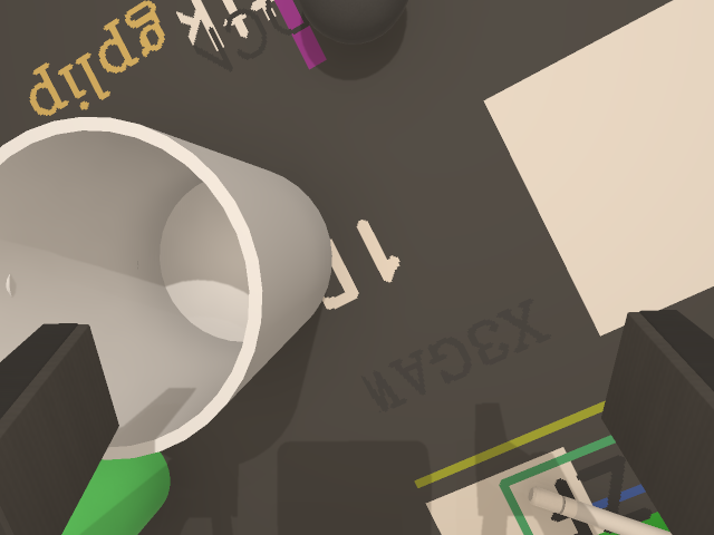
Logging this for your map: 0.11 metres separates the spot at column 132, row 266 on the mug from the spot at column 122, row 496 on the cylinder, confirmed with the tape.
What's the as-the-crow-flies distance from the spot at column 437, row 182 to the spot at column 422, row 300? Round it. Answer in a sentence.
The distance from the spot at column 437, row 182 to the spot at column 422, row 300 is 0.06 metres.

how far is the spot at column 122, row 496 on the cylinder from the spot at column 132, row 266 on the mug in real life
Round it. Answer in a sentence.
Going straight from the spot at column 132, row 266 on the mug to the spot at column 122, row 496 on the cylinder covers 0.11 metres.

